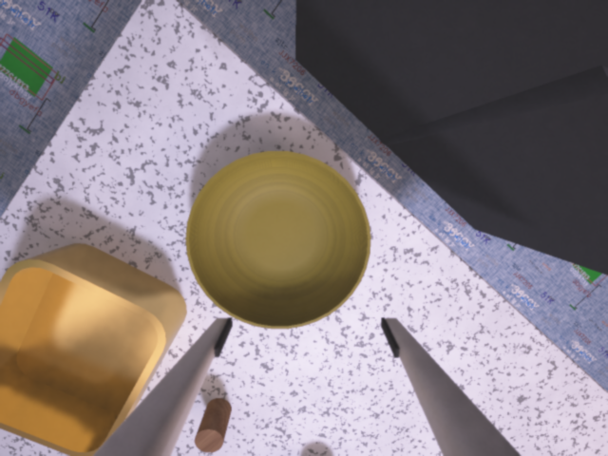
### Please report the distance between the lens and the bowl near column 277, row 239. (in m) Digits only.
0.279

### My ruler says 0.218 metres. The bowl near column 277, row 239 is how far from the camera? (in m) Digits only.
0.218

